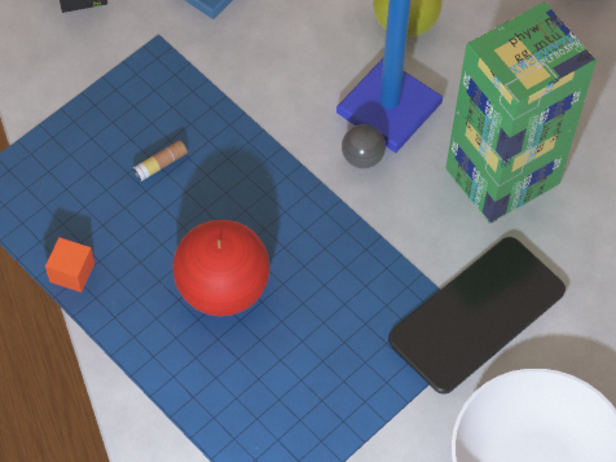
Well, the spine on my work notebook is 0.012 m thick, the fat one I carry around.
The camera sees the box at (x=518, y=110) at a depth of 1.24 m.
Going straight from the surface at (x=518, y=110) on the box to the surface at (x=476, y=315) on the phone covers 0.2 m.
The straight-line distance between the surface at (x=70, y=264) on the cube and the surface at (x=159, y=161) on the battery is 0.13 m.
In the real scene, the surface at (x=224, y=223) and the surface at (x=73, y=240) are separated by 0.15 m, point to point.
